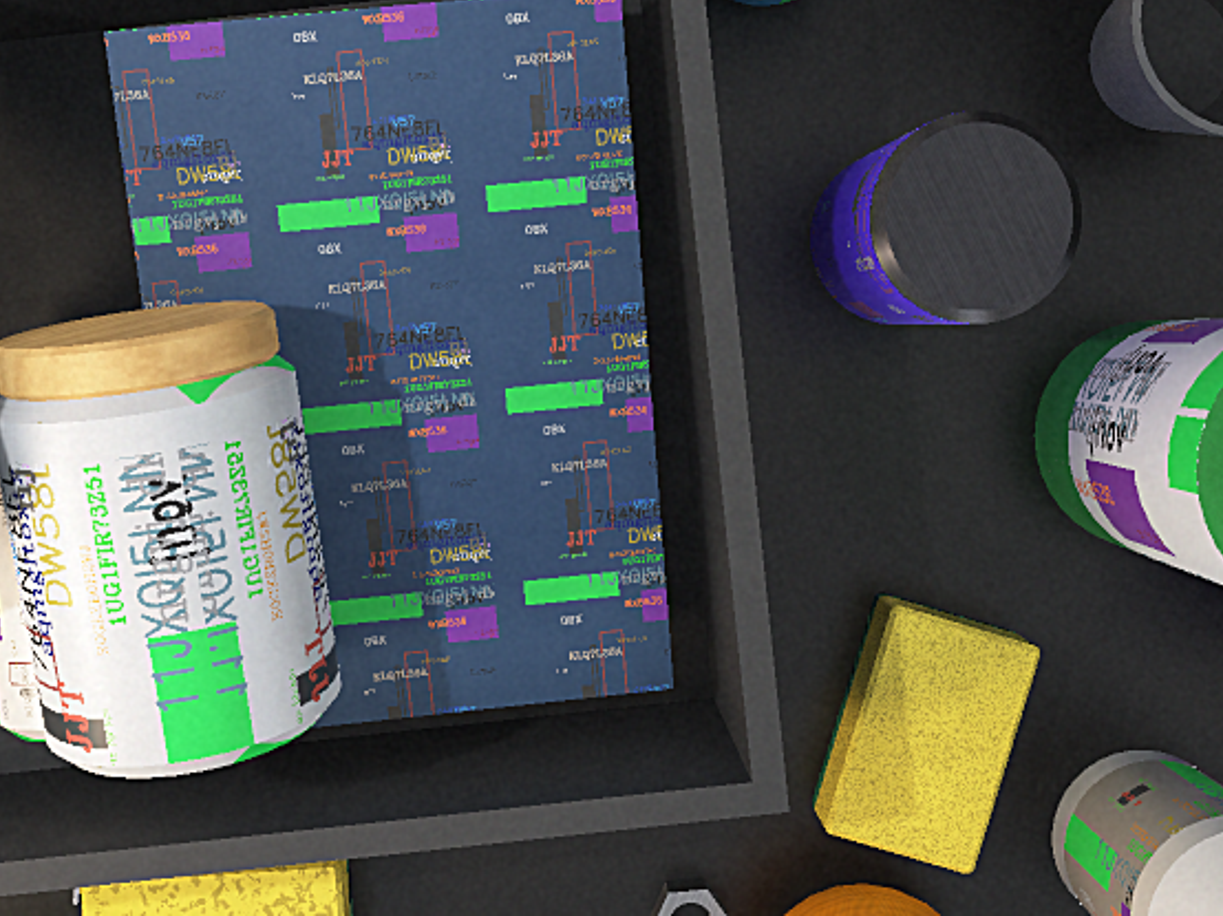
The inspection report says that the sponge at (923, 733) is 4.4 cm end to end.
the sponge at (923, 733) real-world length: 4.4 cm
